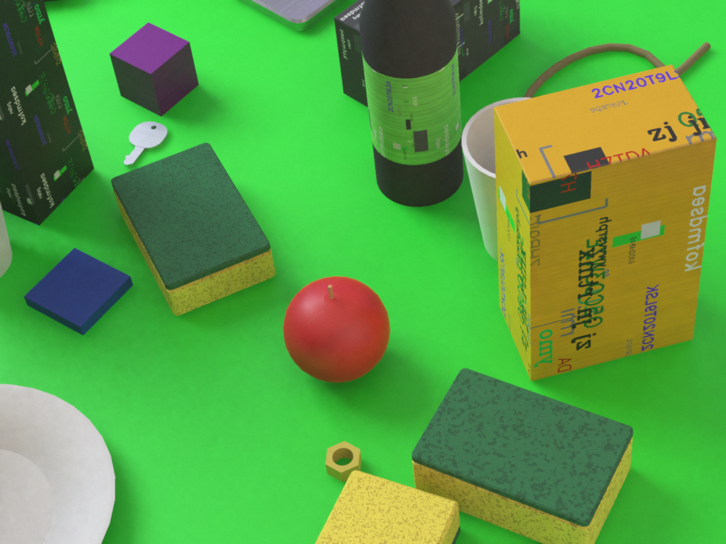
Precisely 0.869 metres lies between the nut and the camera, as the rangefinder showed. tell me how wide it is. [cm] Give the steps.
Depth ≈ 86.9 cm (your figure)
Endpoints: (326, 459), (360, 463)
Size in the image = √((360 - 326)² + (463 - 459)²) = 34 px
Focal length ≈ 1550 px
Real size = depth · size in the image / focal length = 86.9 · 34 / 1550 = 1.9 cm
